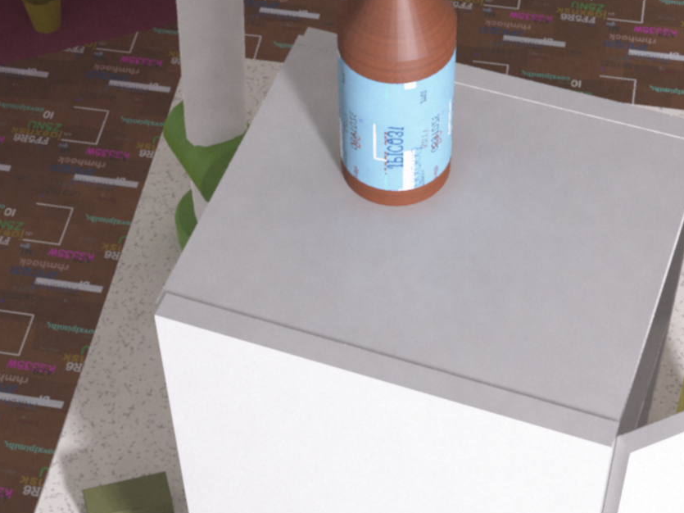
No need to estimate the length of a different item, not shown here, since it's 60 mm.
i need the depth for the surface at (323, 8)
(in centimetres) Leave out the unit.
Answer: 334.8
